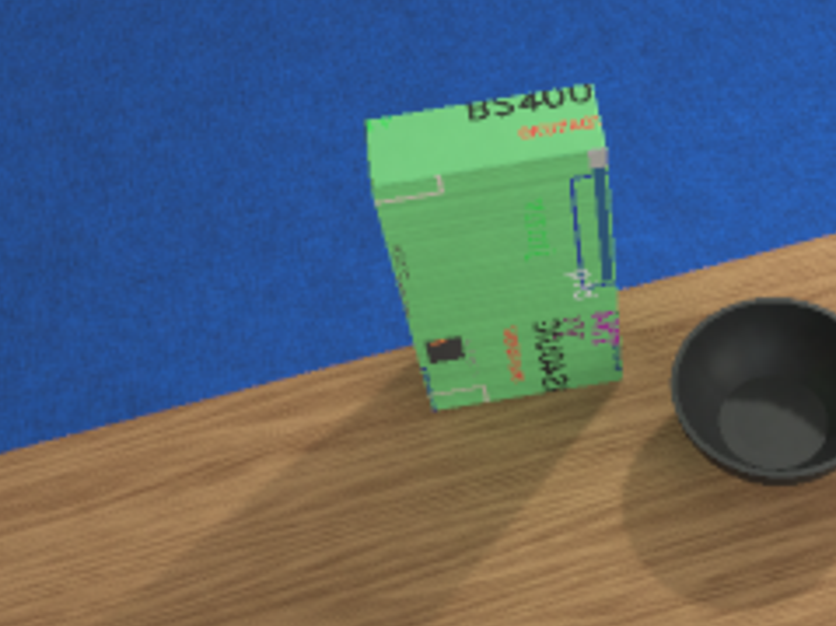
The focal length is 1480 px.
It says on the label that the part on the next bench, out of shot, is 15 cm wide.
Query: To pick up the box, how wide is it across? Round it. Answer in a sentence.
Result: It measures about 9 cm.
